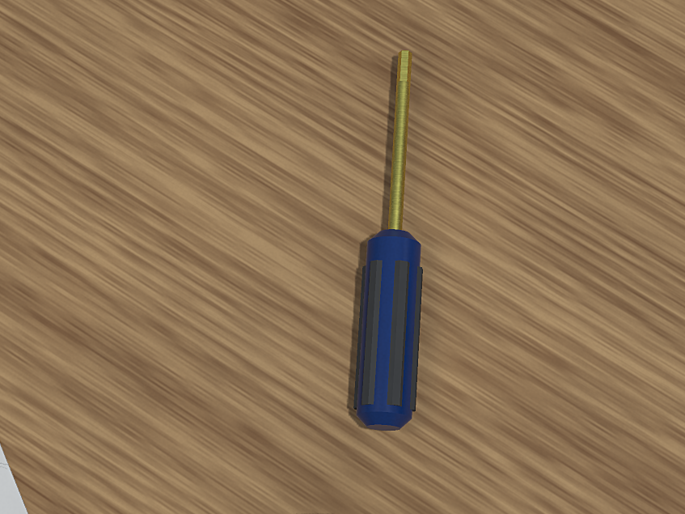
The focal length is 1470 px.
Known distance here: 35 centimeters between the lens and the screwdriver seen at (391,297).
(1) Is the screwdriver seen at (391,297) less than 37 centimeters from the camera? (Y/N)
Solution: Y
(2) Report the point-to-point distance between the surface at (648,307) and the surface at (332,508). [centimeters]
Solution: 9 centimeters
